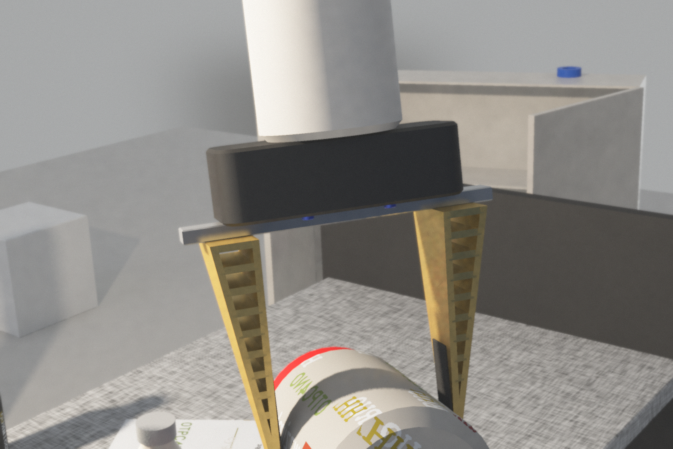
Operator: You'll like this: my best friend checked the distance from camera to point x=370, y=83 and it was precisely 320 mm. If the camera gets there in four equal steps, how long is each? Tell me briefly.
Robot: That would be 80 mm.
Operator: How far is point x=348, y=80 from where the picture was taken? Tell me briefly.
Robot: The distance between the lens and point x=348, y=80 is 316 mm.
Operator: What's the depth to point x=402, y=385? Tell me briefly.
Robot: The distance from the camera to point x=402, y=385 is 339 mm.
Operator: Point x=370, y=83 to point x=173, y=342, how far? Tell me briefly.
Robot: The distance from point x=370, y=83 to point x=173, y=342 is 2671 mm.
